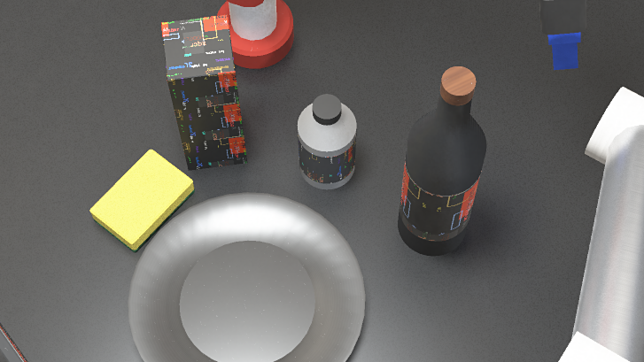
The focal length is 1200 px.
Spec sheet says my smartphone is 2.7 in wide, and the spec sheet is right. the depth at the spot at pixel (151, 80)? 55 in.
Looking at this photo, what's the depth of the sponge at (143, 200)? 51 in.
